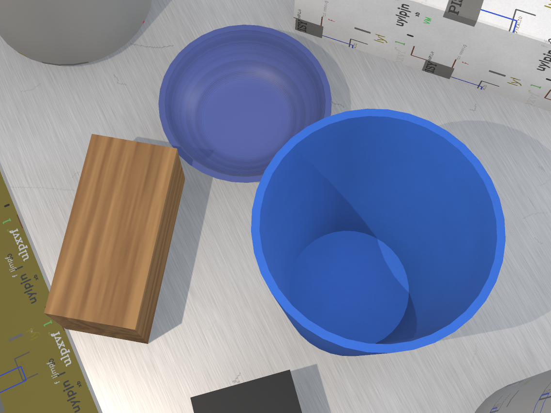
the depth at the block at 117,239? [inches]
About 14.2 inches.
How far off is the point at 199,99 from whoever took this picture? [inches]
About 16.6 inches.
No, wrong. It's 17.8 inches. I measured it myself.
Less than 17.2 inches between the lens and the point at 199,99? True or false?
False.
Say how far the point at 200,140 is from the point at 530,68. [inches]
About 7 inches.
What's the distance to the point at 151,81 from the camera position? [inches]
About 18.2 inches.
